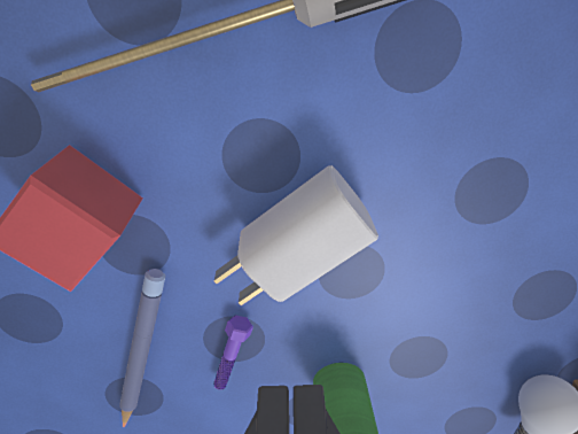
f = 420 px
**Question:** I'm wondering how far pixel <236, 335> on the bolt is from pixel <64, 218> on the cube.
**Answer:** ~80 mm.

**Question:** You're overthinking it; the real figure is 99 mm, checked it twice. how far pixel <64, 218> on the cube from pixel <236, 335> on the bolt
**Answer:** 99 mm.

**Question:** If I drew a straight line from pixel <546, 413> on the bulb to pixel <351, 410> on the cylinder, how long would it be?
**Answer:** ~108 mm.

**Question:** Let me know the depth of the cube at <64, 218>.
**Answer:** ~150 mm.

